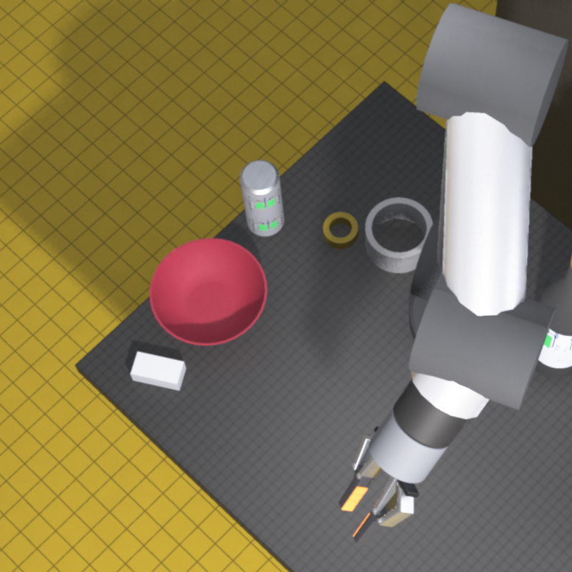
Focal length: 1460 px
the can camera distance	1.96 meters
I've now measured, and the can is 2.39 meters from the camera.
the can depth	2.39 meters
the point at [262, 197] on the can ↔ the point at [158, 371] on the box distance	0.33 meters
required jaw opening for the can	0.06 meters
